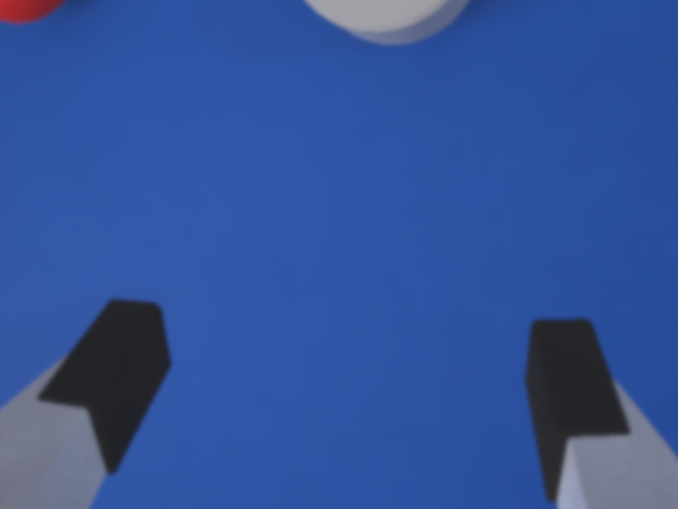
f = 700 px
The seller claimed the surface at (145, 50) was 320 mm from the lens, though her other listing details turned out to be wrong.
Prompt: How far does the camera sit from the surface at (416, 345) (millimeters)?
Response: 205

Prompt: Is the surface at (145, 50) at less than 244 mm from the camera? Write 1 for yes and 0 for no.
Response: 1

